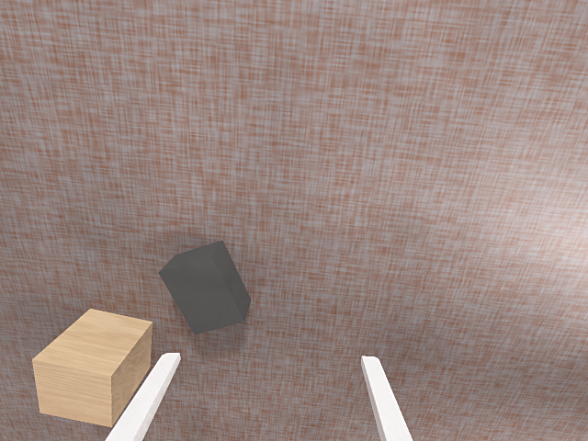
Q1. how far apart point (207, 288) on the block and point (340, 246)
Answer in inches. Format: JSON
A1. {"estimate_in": 3.1}

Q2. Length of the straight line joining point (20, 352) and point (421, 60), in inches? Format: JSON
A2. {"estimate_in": 12.6}

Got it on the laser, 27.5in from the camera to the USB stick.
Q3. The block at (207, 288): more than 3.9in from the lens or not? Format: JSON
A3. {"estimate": true}

